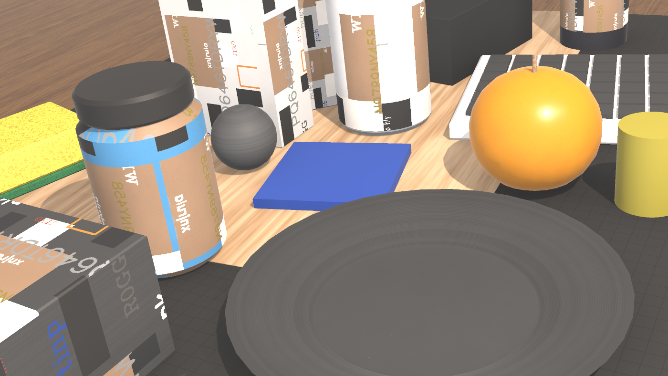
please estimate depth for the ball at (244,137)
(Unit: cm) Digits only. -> 52.3
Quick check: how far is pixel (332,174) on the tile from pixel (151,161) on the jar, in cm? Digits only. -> 13.9
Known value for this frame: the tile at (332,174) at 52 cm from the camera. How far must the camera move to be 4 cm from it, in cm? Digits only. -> 48
